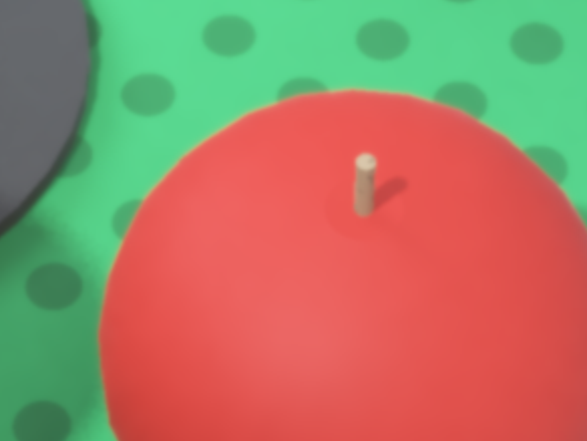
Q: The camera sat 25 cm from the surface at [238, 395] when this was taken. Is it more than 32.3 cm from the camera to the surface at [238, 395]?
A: No.
